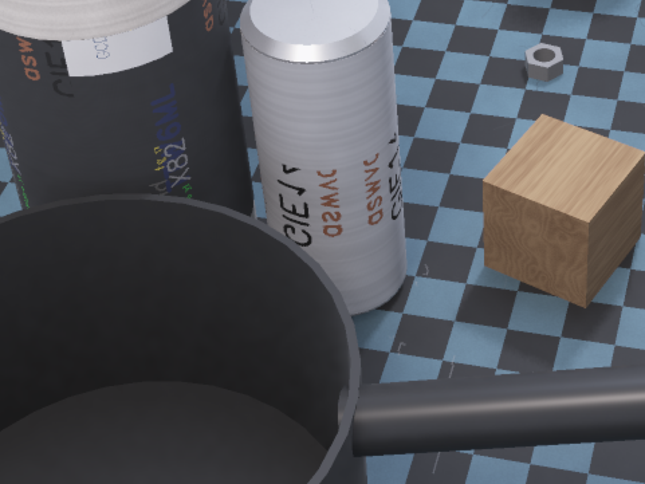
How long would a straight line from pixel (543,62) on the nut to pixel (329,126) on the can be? 19.5 centimetres
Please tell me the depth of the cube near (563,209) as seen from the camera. Around 62.8 centimetres.
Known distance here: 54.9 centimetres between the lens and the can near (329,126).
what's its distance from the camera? The answer is 54.9 centimetres.
